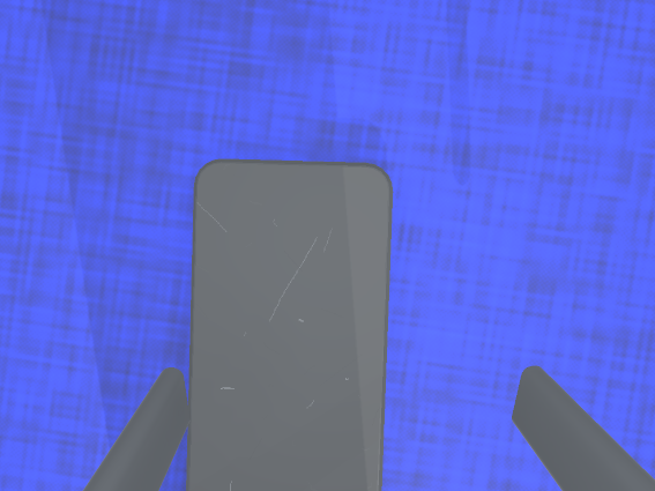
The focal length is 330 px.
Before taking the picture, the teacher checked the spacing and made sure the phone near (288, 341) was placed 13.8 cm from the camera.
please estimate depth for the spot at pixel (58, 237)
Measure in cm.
14.6 cm

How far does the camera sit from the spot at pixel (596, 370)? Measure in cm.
15 cm

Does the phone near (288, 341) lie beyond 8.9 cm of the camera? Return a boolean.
true

